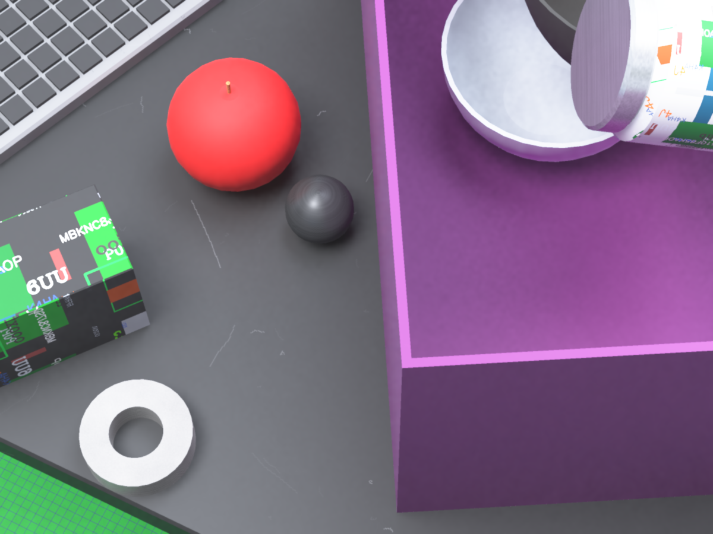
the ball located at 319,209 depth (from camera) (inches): 39.2
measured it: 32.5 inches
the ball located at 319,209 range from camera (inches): 32.5
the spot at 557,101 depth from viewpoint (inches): 34.8
